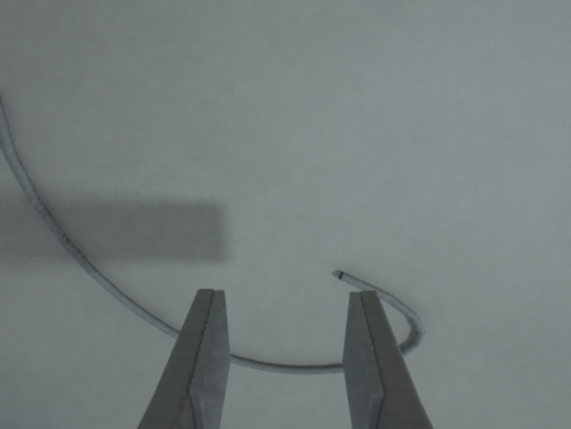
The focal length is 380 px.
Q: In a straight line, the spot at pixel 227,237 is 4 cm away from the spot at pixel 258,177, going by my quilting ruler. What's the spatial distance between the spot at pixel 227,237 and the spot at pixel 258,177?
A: 4 cm.
